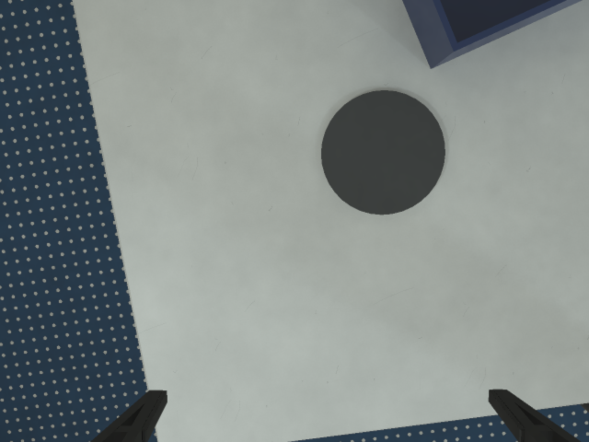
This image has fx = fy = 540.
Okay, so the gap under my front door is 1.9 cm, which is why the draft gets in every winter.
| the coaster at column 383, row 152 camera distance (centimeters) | 40.2 |
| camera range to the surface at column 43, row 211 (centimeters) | 132.7 |
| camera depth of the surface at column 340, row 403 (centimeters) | 43 |
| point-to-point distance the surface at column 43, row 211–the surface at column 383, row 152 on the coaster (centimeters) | 115 |
